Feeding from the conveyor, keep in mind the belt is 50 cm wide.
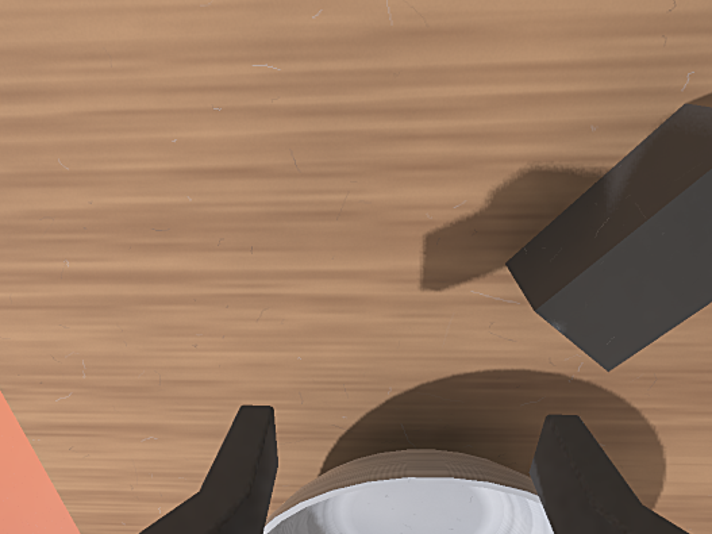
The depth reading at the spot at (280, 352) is 16.5 cm.
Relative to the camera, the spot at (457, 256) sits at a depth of 14.1 cm.
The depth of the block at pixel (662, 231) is 10.2 cm.
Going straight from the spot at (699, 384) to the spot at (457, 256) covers 11.7 cm.
